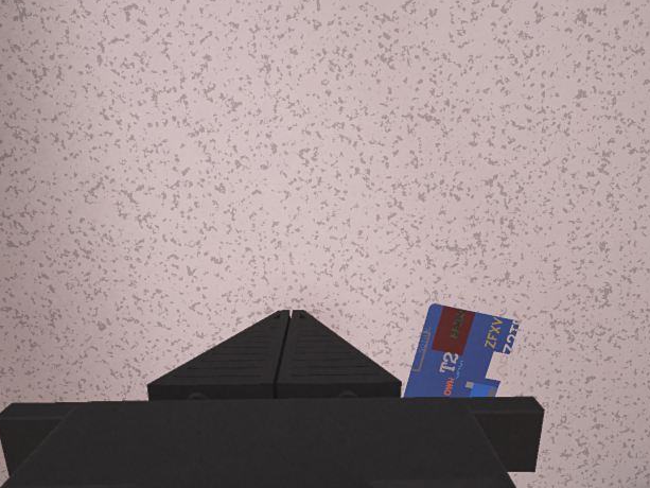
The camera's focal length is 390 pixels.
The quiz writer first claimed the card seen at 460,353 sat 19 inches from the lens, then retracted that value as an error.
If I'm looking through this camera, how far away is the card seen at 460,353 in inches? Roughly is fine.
Approximately 9 inches.

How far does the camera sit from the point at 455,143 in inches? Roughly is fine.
Approximately 8 inches.

